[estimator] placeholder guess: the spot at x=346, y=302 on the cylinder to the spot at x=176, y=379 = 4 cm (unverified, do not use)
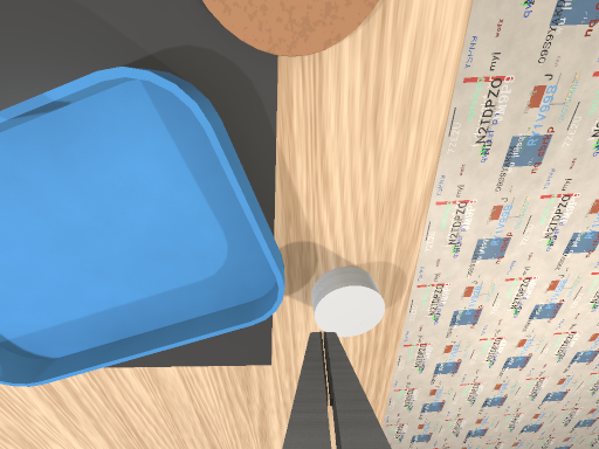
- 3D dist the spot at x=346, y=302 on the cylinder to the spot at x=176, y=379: 20 cm.
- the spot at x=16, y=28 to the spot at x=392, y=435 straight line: 233 cm.
